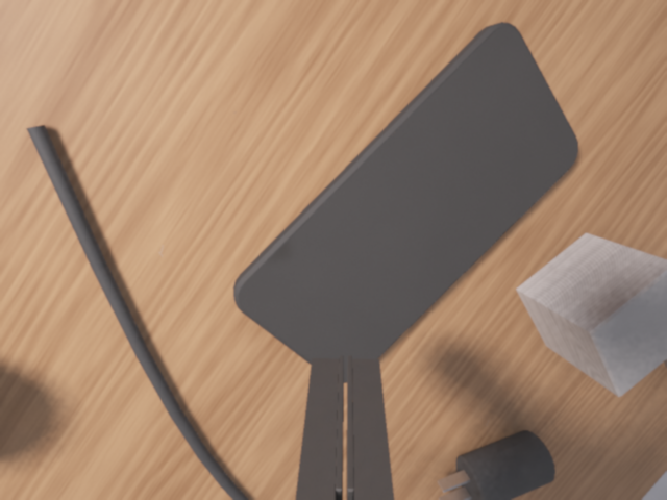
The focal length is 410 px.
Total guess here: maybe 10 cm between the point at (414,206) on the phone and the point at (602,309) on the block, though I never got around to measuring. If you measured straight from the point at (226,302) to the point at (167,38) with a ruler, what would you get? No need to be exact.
10 cm
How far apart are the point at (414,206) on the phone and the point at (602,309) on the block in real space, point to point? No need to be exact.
9 cm
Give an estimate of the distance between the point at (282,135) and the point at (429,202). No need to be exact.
6 cm
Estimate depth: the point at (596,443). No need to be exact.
27 cm
